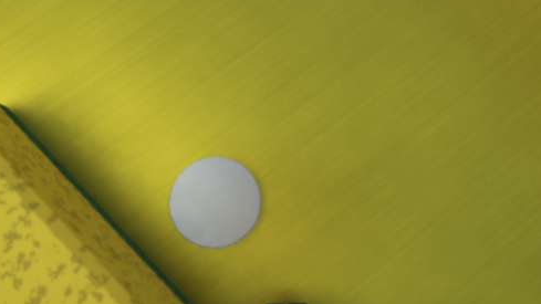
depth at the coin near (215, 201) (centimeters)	13
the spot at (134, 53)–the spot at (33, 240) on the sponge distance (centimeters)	6
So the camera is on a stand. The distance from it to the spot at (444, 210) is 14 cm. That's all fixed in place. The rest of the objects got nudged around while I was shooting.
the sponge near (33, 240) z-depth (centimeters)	10
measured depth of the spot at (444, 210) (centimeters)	14
